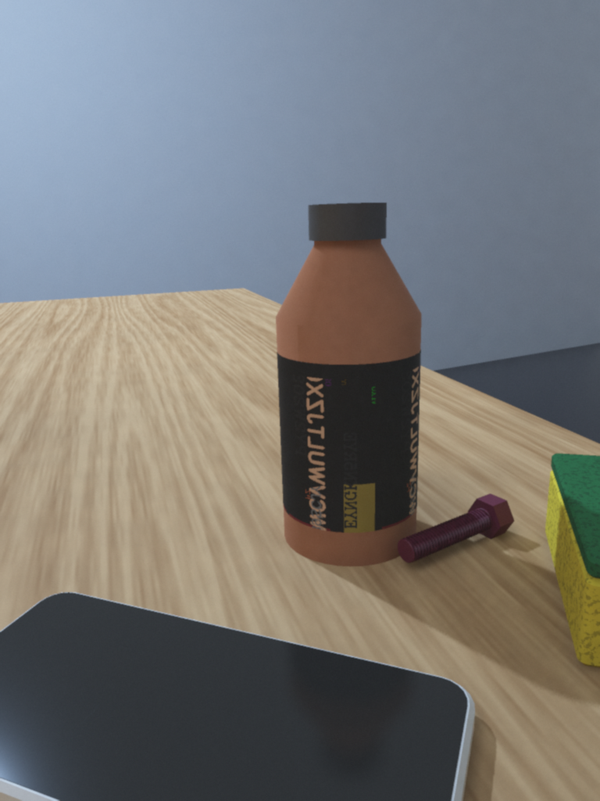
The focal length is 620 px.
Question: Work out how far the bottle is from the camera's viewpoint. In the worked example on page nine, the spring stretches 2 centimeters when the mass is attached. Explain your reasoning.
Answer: True size ≈ 13.9 cm
Endpoints: (348, 203), (348, 565)
Size in the image = 565 − 203 = 362 px
Depth = focal length × true size / size in the image = 620 × 13.9 / 362 = 23.8 cm
